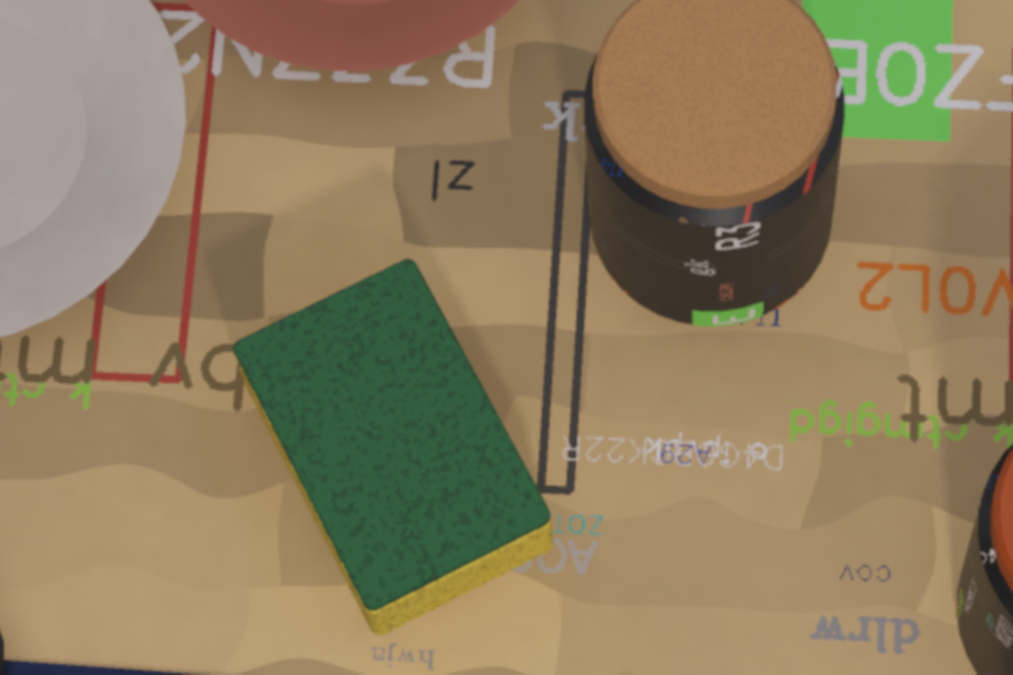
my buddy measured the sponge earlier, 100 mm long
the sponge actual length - 100 mm.
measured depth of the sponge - 1067 mm.
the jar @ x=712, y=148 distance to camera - 1022 mm.
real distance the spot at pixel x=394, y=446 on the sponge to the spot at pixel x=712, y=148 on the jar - 138 mm.
